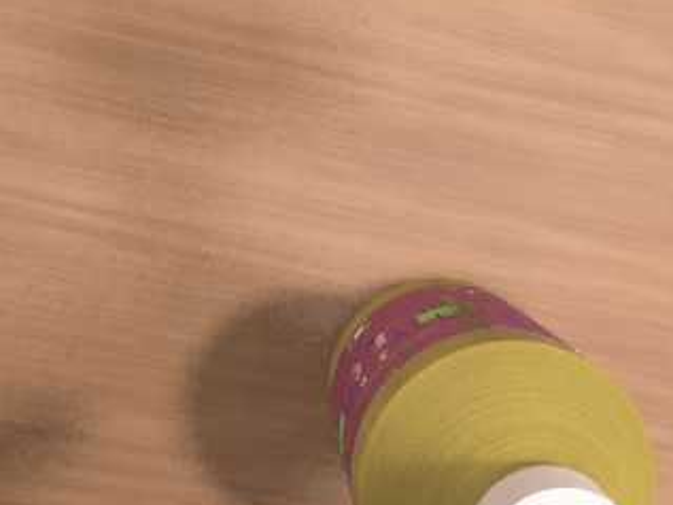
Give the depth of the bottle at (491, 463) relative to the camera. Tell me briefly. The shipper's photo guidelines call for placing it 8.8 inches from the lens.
Somewhere near 8.4 inches.

